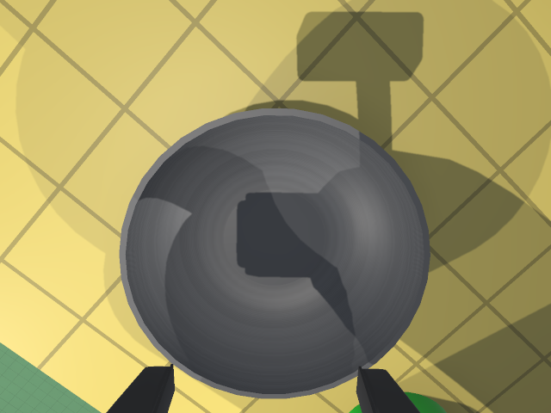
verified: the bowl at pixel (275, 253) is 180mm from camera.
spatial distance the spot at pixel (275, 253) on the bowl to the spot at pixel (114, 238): 72mm.
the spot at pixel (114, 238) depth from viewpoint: 180mm.
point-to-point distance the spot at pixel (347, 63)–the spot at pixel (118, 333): 160mm.
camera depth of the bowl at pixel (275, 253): 180mm.
